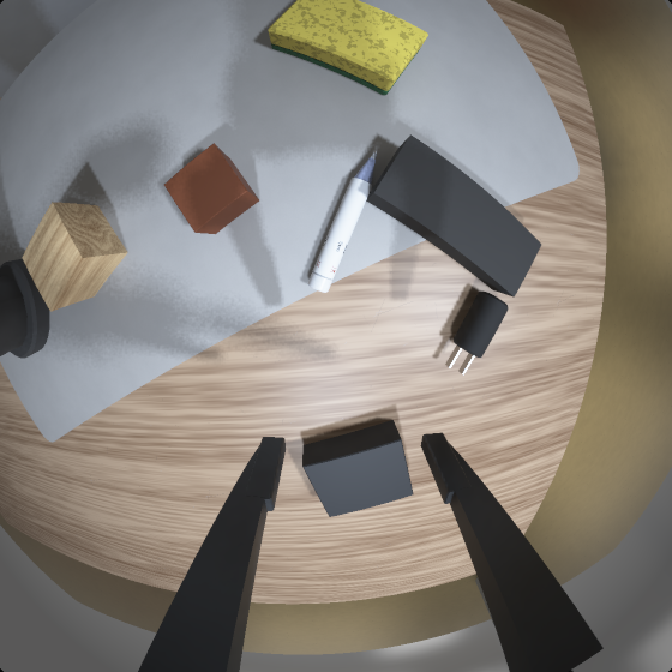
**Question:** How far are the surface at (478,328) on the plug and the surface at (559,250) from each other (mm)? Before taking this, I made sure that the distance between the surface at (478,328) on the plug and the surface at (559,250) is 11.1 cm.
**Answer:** 111 mm.

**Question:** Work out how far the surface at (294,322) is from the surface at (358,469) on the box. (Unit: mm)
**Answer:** 114 mm.

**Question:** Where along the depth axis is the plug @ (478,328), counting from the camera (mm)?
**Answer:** 174 mm.

